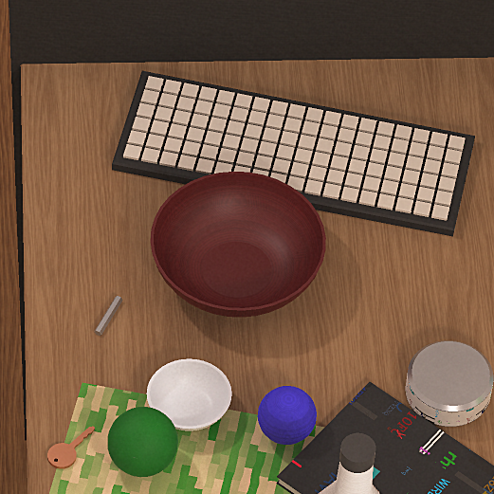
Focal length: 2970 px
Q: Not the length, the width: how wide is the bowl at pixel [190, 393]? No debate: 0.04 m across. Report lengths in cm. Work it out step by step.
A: Actual size = 4.0 cm (given)
There's nothing to calculate: the width is 4.0 cm.
